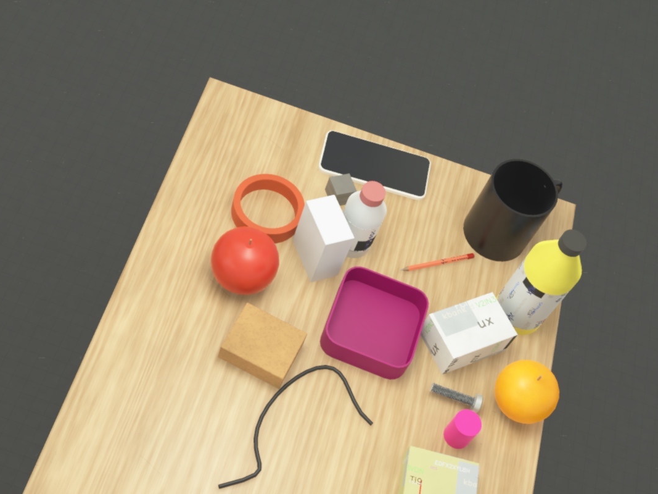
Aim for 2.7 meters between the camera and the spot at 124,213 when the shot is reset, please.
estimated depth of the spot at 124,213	2.328 meters
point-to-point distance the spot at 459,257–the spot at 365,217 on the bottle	0.172 meters
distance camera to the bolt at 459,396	1.231 meters
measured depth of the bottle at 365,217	1.25 meters
